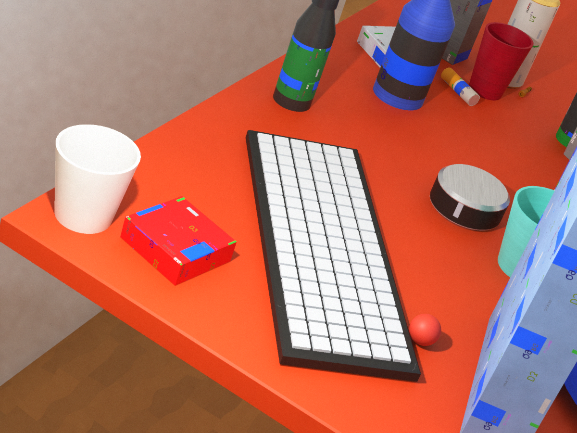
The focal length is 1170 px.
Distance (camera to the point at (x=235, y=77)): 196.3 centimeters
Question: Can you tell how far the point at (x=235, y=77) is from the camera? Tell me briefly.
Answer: Depth: 196.3 centimeters.

